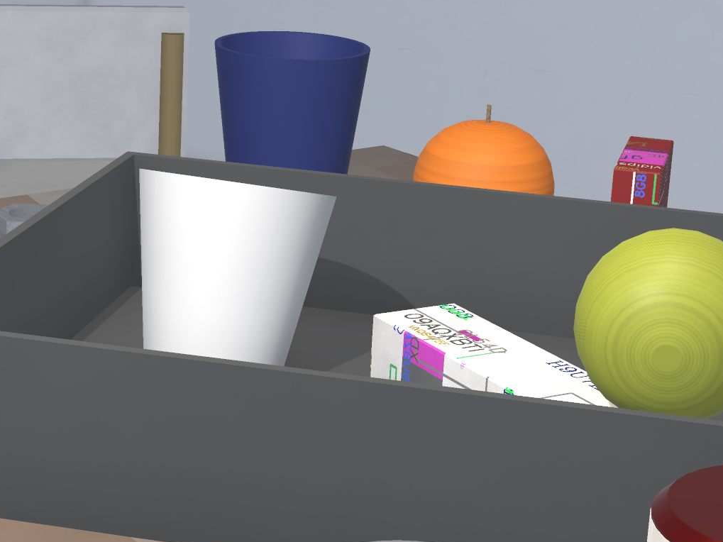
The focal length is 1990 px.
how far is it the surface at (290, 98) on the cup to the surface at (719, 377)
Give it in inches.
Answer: 17.2
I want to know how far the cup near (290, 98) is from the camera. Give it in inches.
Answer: 44.7
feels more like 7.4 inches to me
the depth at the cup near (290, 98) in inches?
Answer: 44.7
